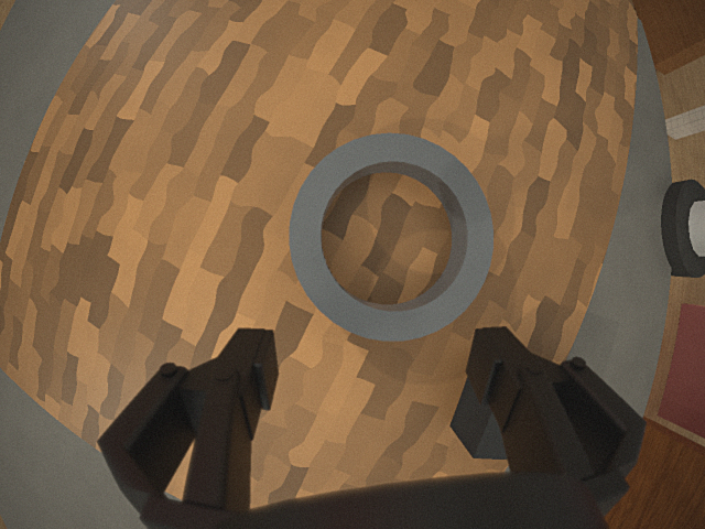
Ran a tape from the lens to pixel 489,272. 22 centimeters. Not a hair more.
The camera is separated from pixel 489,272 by 22 centimeters.
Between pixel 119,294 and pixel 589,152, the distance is 38 centimeters.
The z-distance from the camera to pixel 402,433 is 22 centimeters.
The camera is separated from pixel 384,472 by 22 centimeters.
